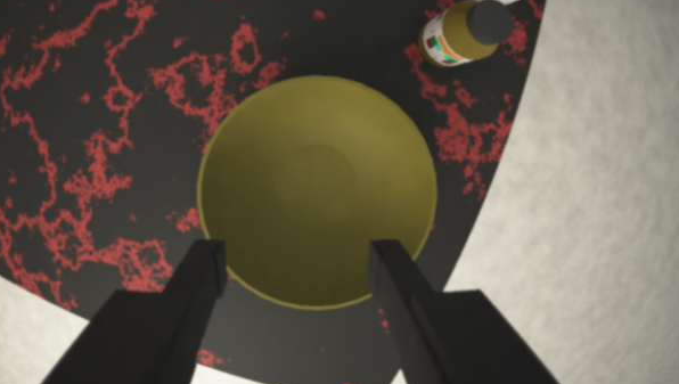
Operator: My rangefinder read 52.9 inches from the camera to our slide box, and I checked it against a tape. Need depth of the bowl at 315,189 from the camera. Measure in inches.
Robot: Roughly 12.7 inches.
